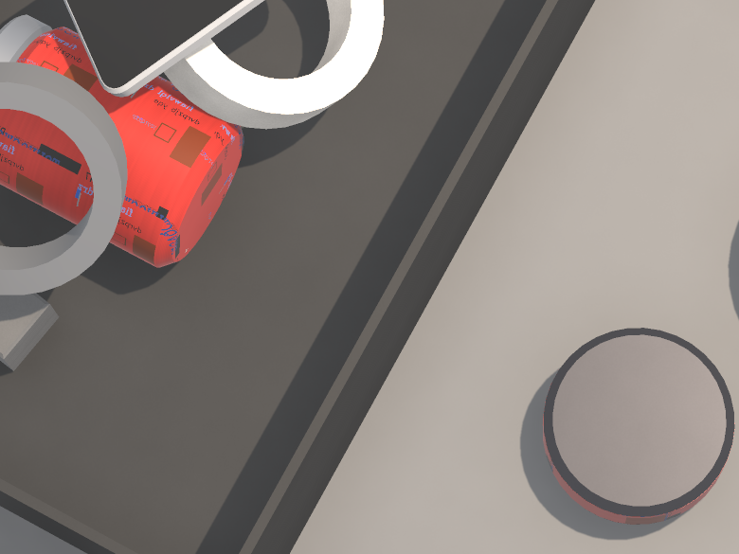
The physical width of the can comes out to 0.08 m.
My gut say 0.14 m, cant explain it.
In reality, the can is 0.08 m wide.
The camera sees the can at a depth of 1.39 m.
